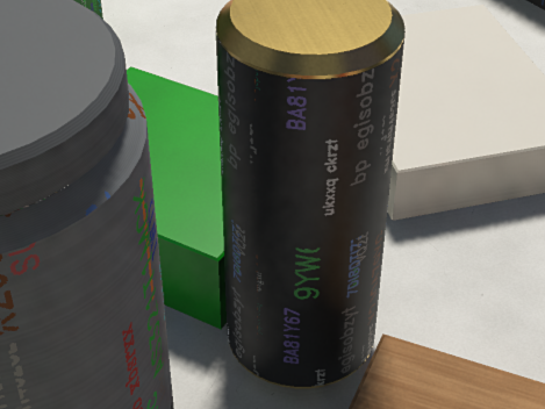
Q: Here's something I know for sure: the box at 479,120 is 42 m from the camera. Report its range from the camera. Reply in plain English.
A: That 42 m doesn't fit this picture. I'd estimate 42.4 centimeters.
